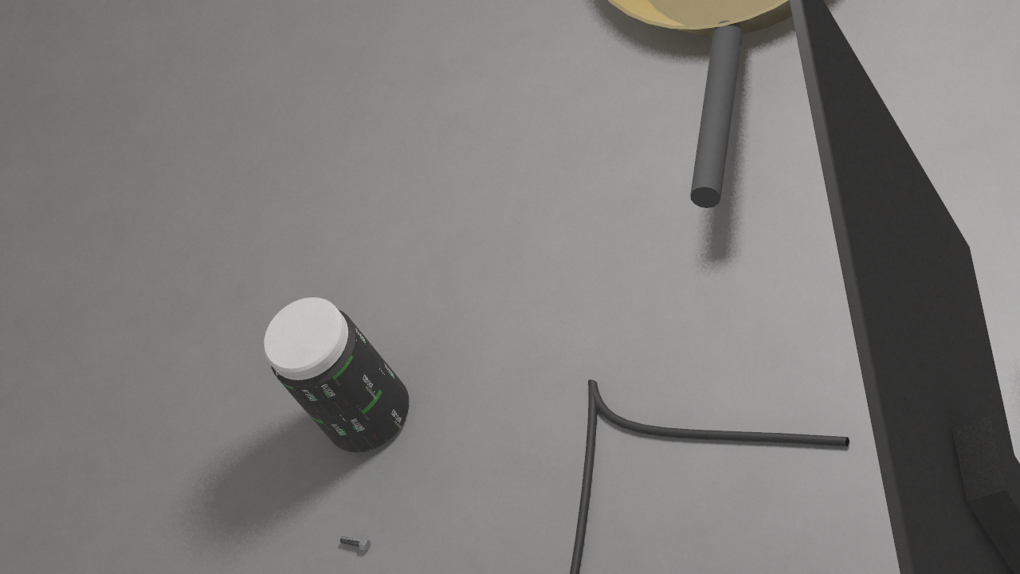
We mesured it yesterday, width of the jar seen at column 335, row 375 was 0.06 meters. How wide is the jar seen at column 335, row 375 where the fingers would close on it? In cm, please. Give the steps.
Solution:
Actual span = 6.0 cm (given)
No estimate is needed, so the answer is 6.0 cm.
